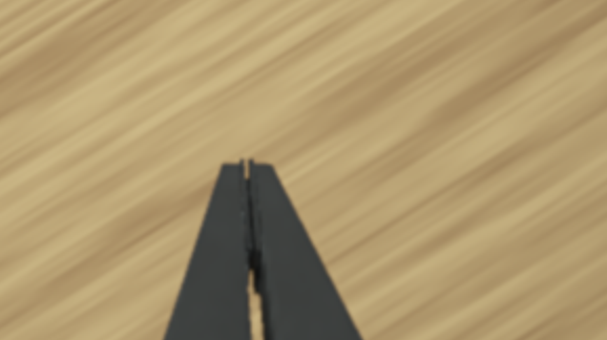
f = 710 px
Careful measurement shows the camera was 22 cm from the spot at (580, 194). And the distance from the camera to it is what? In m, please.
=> 0.22 m.
